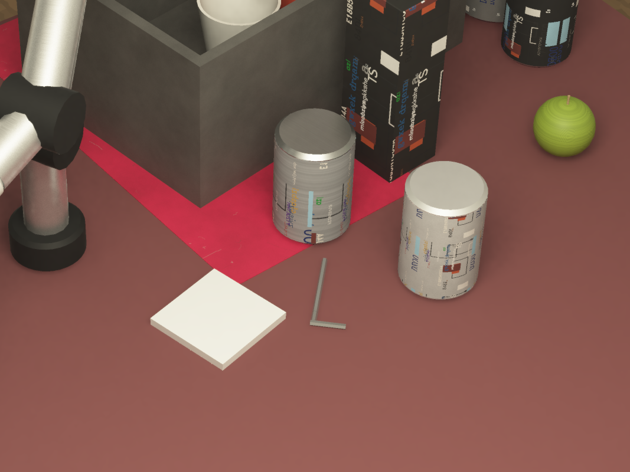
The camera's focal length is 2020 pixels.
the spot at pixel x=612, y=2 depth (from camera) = 365 centimetres
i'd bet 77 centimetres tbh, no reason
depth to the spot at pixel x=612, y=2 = 365 centimetres
